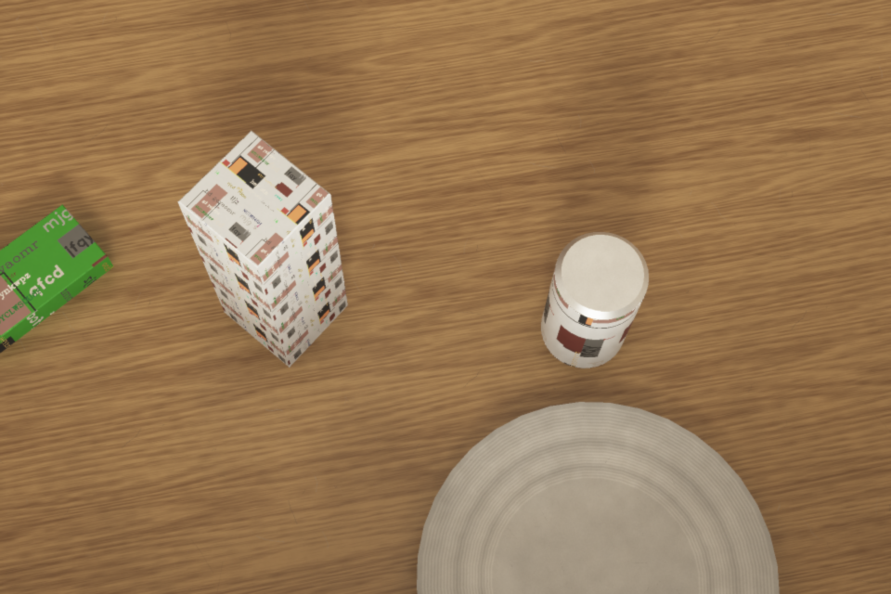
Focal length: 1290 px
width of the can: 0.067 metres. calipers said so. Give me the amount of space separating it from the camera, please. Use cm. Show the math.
Real span ≈ 6.7 cm (given)
Edges: (551, 281), (633, 318)
Apparent span = √((633 − 551)² + (318 − 281)²) = 90 px
Distance from the camera = focal length × real span ÷ apparent span = 1290 × 6.7 ÷ 90 = 96.0 cm
